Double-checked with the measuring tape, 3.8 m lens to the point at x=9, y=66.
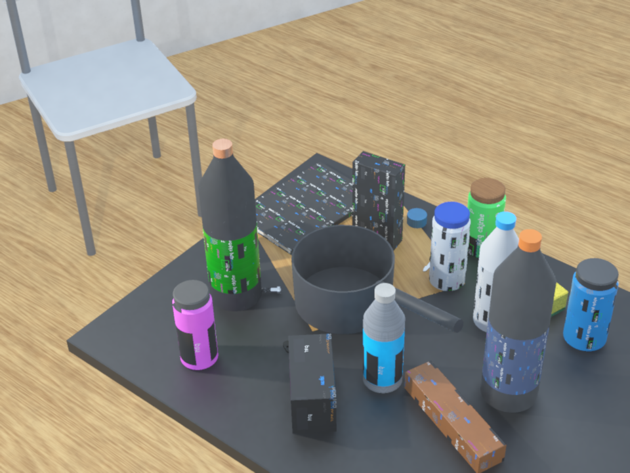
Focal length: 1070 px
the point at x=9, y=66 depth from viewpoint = 3.8 m
